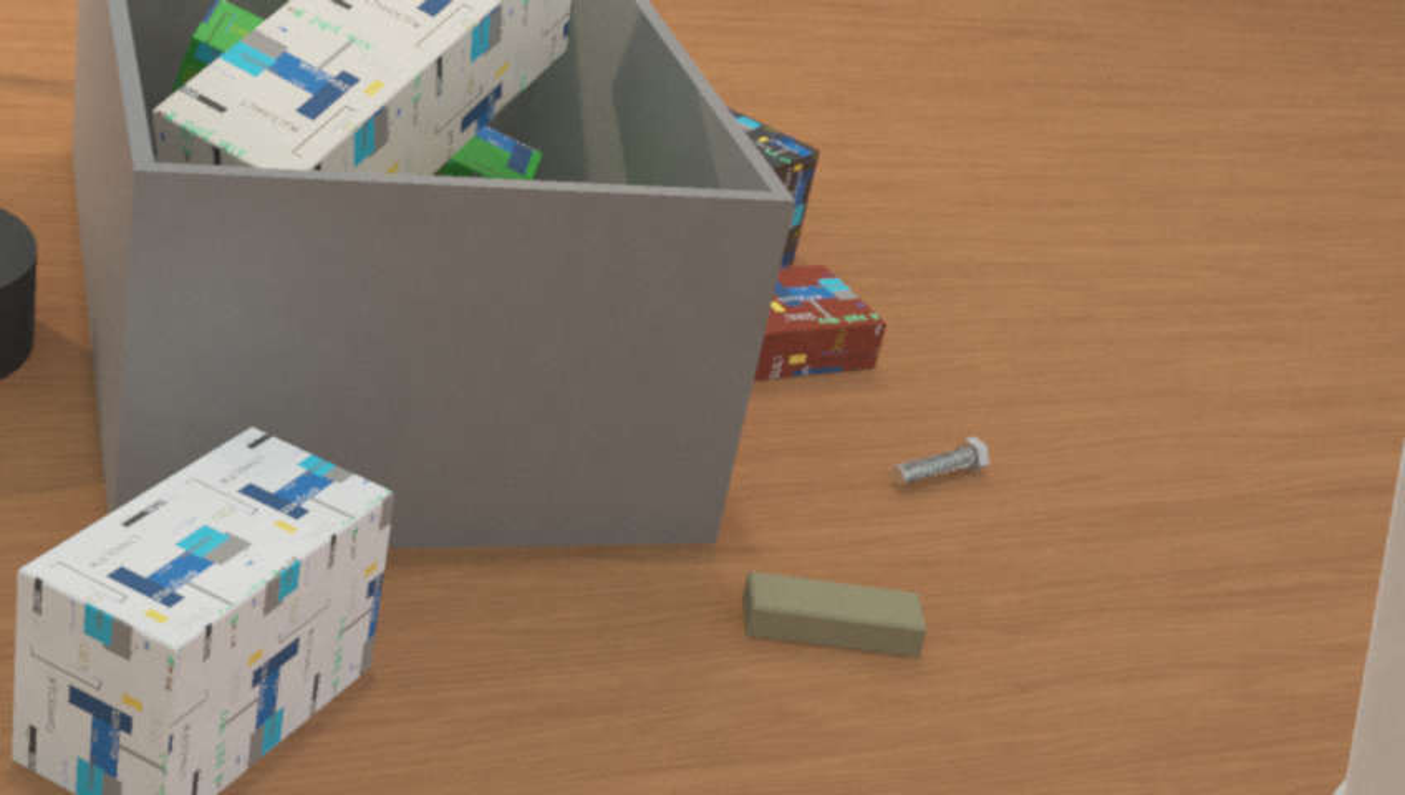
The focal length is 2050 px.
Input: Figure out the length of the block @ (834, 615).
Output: Approximately 7.8cm
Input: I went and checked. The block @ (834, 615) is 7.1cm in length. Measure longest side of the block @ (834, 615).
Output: 7.1cm
